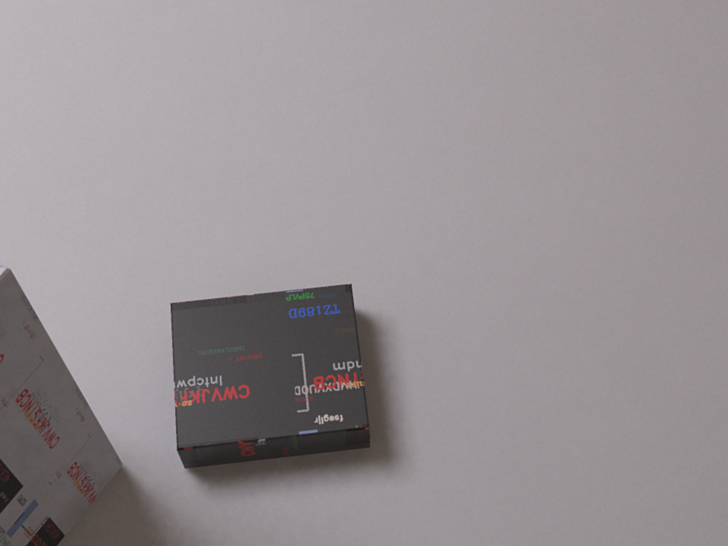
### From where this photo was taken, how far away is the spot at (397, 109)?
roughly 22.6 in

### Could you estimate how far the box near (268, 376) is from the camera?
roughly 19.1 in

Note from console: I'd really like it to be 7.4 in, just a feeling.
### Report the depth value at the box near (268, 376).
roughly 19.1 in

